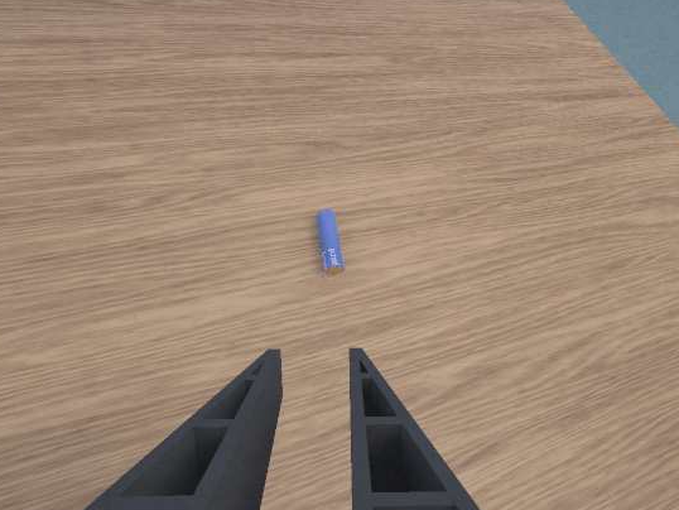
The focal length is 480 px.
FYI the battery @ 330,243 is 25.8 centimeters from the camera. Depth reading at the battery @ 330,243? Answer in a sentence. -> The distance between the lens and the battery @ 330,243 is 25.8 centimeters.
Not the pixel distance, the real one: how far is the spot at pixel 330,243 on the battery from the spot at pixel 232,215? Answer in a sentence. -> The Euclidean distance from the spot at pixel 330,243 on the battery to the spot at pixel 232,215 measures 5.7 centimeters.
